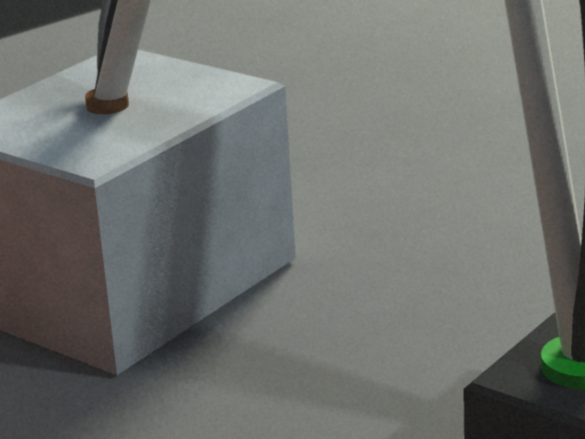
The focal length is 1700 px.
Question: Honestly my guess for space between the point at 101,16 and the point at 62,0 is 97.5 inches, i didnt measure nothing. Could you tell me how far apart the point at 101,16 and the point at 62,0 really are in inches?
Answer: 126.8 inches.

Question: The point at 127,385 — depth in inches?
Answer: 24.7 inches.

